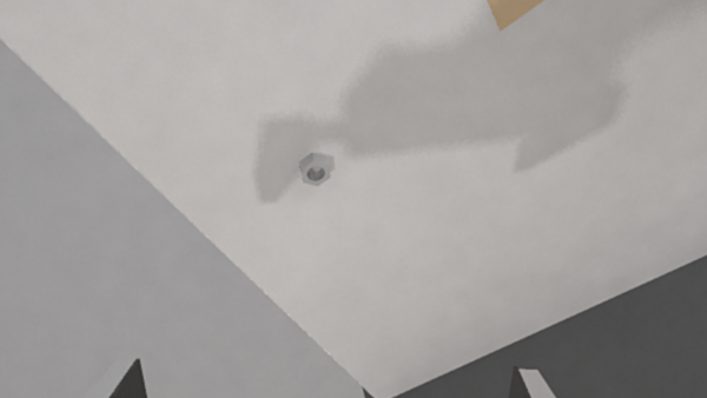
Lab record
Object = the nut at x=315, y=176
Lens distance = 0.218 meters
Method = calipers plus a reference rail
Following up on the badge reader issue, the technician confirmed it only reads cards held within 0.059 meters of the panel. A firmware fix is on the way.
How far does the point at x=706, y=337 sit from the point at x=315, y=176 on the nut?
around 0.298 meters
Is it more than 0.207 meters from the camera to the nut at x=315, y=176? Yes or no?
yes
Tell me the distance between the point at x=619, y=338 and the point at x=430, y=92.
around 0.256 meters
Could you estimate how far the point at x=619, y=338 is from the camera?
around 0.338 meters
